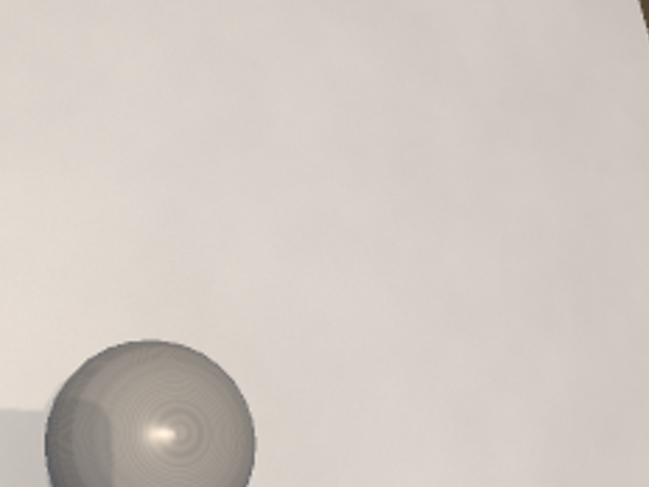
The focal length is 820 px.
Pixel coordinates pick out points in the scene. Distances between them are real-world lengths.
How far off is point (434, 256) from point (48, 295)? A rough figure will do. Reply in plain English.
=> The vector from point (48, 295) to point (434, 256) has a length of 0.1 m.
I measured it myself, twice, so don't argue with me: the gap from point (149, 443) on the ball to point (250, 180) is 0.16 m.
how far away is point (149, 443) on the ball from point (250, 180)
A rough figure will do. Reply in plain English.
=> In the real scene, point (149, 443) on the ball and point (250, 180) are separated by 0.16 m, point to point.
